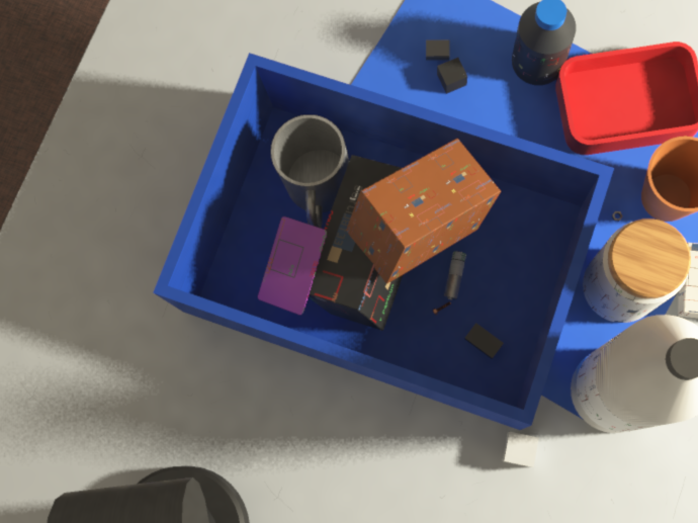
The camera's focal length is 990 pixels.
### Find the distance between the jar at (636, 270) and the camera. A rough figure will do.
The distance from the camera to the jar at (636, 270) is 90 centimetres.

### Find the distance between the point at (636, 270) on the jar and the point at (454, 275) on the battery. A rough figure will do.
The direct distance between the point at (636, 270) on the jar and the point at (454, 275) on the battery works out to 21 centimetres.

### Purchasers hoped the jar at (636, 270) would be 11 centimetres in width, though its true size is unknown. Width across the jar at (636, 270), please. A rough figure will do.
Width-wise, the jar at (636, 270) comes in at 7 centimetres.

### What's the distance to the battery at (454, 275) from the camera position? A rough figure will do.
The camera sees the battery at (454, 275) at a depth of 104 centimetres.

